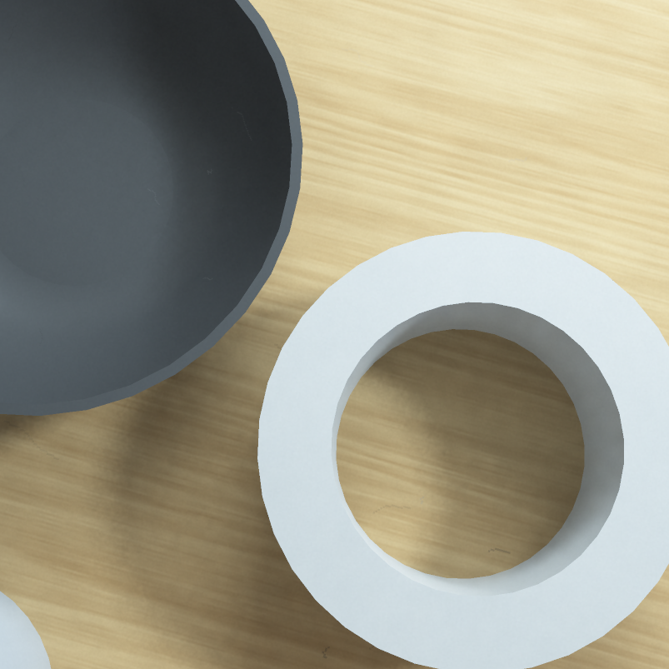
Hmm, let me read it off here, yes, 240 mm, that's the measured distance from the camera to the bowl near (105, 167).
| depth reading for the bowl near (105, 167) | 240 mm. |
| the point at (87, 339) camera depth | 229 mm. |
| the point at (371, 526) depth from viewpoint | 229 mm. |
